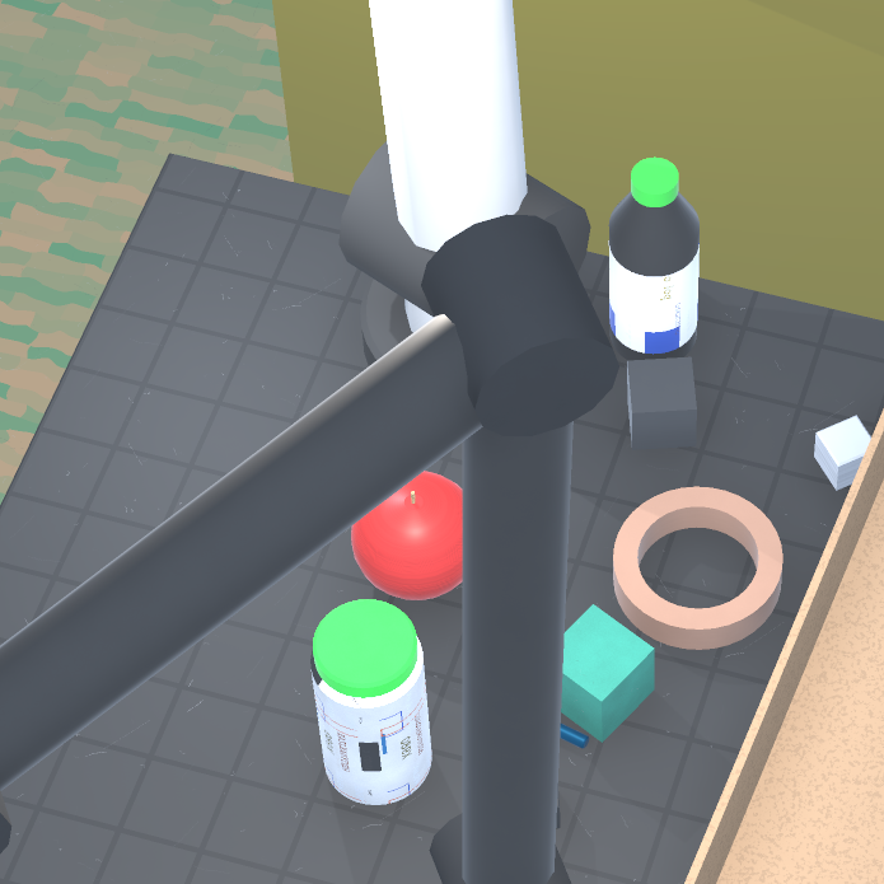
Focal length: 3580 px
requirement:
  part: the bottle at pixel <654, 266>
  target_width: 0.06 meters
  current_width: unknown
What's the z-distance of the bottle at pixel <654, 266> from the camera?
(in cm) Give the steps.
Physical span ≈ 5.7 cm
Opposite edges: (609, 258), (698, 258)
Span in the image = 698 − 609 = 89 px
Distance = focal length × physical span ÷ span in the image = 3580 × 5.7 ÷ 89 = 229.3 cm
